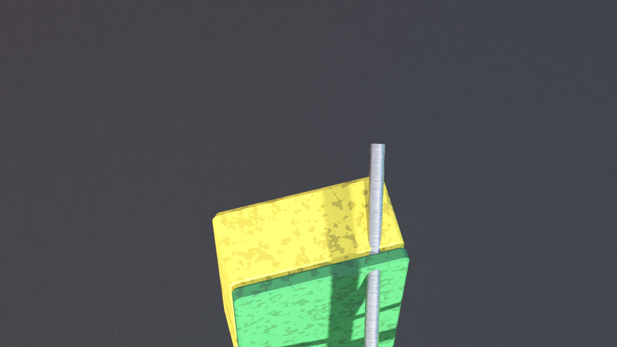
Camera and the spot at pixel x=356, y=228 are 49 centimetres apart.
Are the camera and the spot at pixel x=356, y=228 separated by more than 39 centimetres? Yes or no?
Yes
